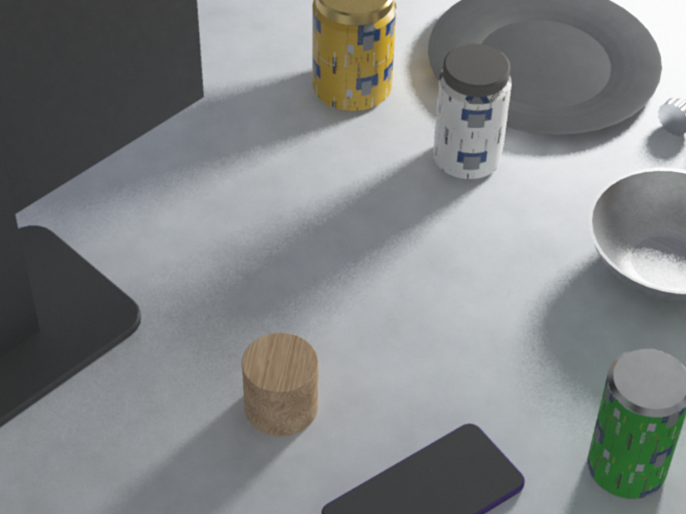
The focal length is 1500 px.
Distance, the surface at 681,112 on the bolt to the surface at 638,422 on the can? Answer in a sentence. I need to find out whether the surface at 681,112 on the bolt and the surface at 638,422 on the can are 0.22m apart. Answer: As the crow flies, the surface at 681,112 on the bolt to the surface at 638,422 on the can is 0.454m.
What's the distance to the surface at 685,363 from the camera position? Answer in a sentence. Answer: Relative to the camera, the surface at 685,363 sits at a depth of 1.318m.
